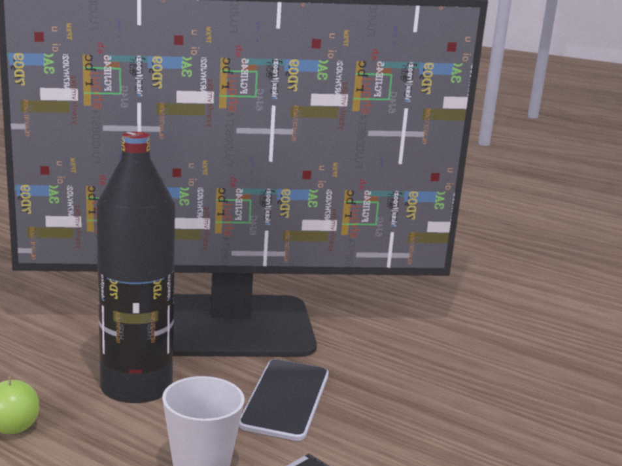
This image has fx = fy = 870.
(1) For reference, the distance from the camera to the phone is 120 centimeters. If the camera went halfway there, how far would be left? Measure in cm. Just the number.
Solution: 60
